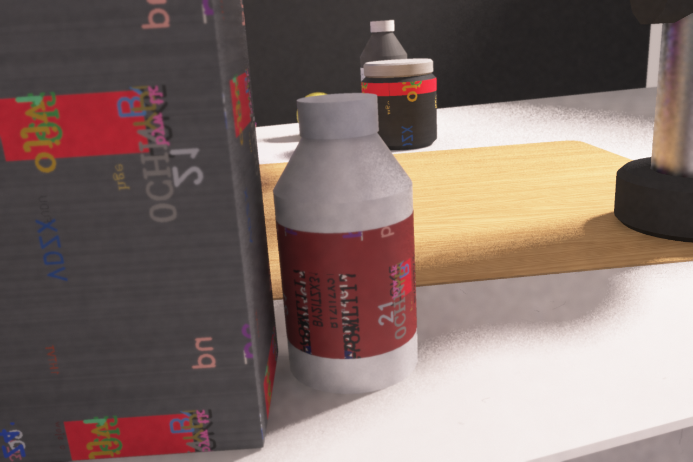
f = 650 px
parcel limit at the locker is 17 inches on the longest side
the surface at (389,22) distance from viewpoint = 32 inches
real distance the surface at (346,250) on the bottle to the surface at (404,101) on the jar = 19.5 inches
